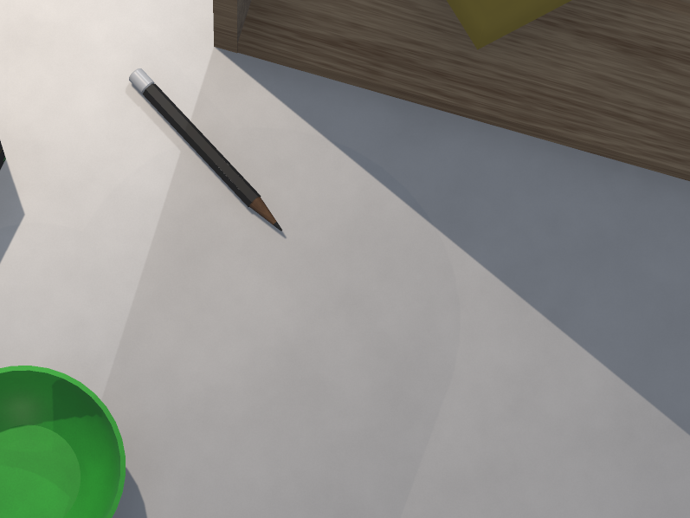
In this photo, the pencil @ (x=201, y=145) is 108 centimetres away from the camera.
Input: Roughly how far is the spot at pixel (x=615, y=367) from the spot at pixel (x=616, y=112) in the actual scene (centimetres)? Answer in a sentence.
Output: Measured point to point, the spot at pixel (x=615, y=367) and the spot at pixel (x=616, y=112) are 13 centimetres apart.
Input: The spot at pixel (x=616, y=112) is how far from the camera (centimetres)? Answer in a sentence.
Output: The spot at pixel (x=616, y=112) is at a depth of 109 centimetres.
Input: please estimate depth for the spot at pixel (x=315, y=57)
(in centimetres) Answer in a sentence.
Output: The spot at pixel (x=315, y=57) is at a depth of 109 centimetres.
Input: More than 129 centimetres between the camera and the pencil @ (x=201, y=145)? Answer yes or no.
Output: No
